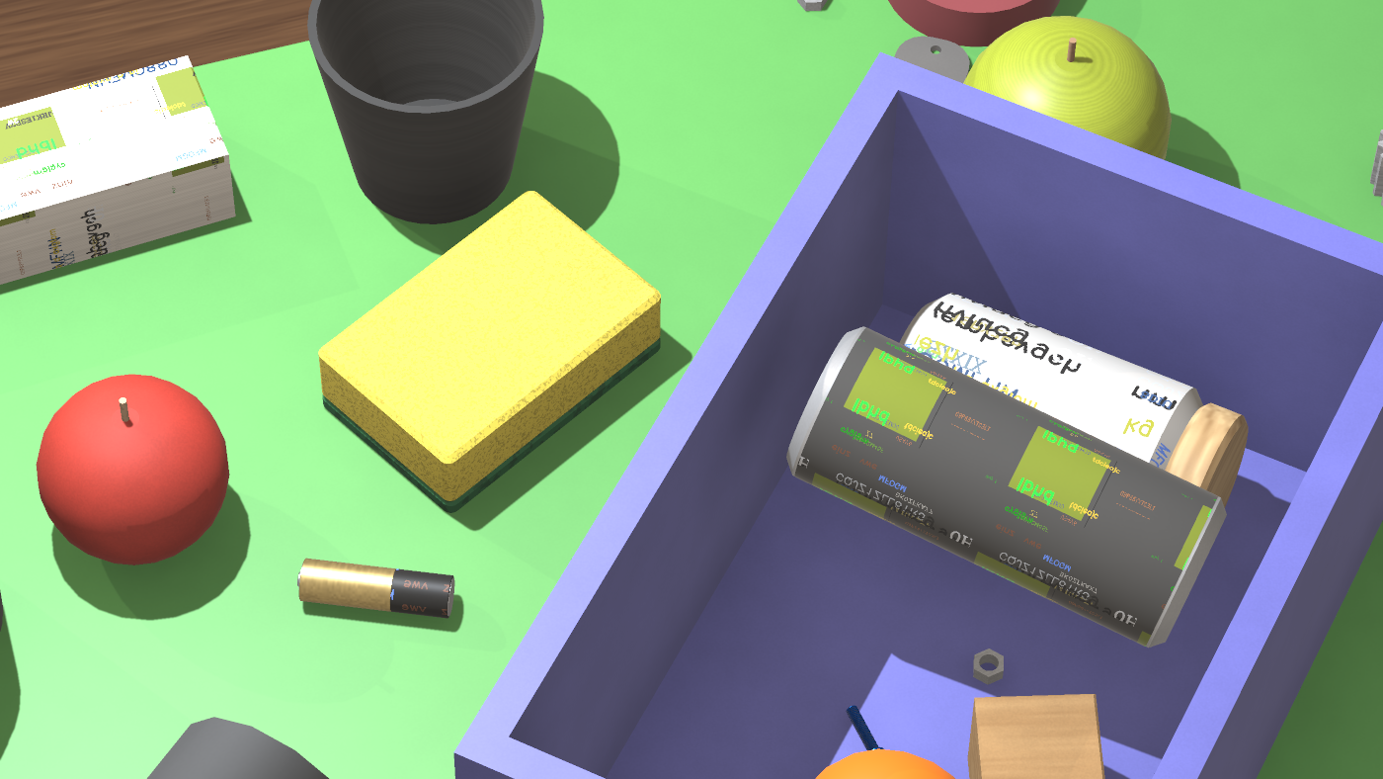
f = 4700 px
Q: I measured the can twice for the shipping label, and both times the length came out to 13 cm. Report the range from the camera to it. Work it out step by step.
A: Actual size = 13.0 cm (your figure)
Edges: (812, 394), (1195, 578)
Size in pixels = sqrt((1195 - 812)^2 + (578 - 394)^2) = 425 px
Depth = focal length * actual size / size in pixels = 4700 * 13.0 / 425 = 143.8 cm
